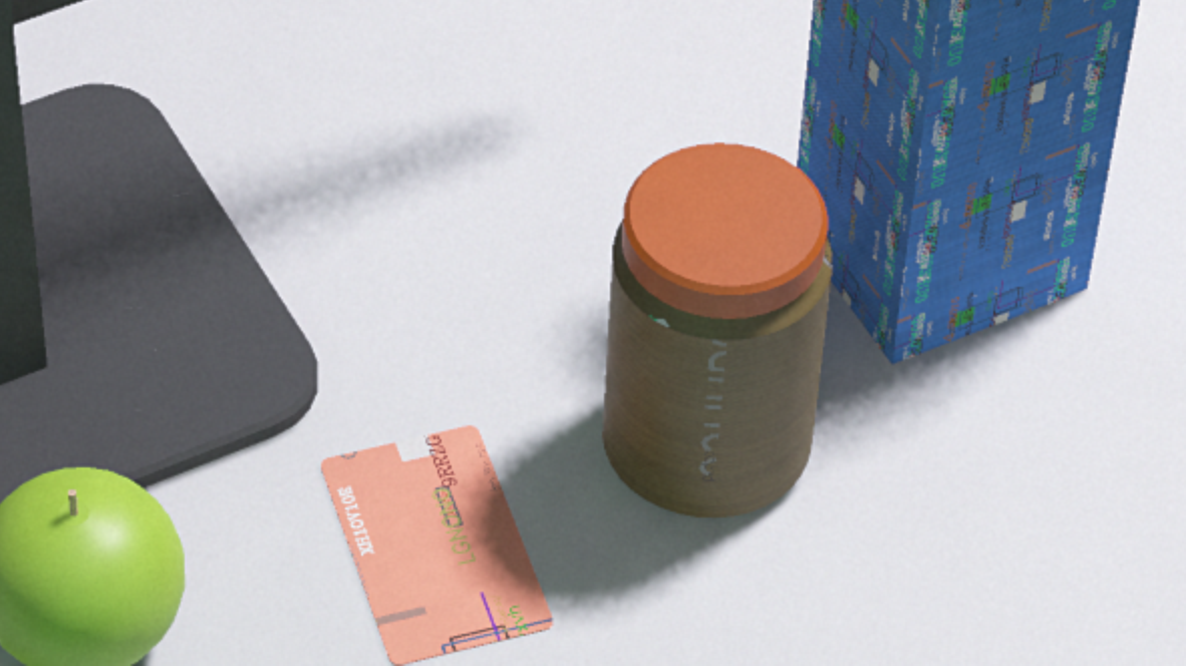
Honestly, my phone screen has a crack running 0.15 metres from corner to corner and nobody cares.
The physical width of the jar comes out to 0.07 metres.
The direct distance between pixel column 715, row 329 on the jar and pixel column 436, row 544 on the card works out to 0.13 metres.
